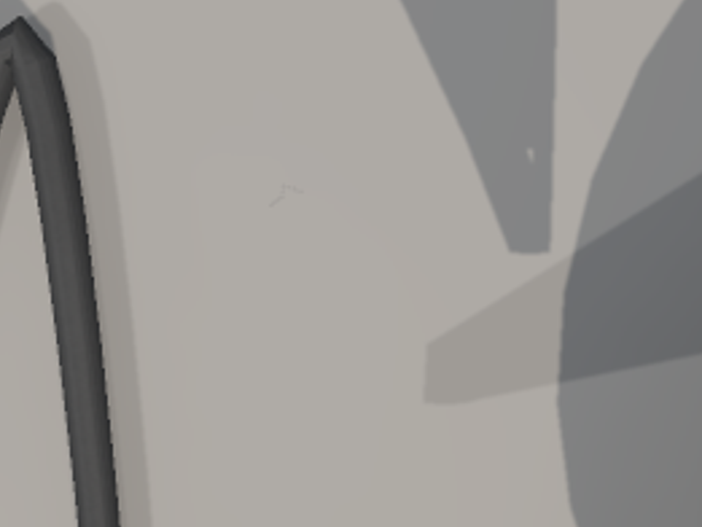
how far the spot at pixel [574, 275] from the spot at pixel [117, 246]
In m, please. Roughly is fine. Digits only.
0.06
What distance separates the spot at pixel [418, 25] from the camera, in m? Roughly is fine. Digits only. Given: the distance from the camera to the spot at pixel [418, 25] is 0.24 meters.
0.24
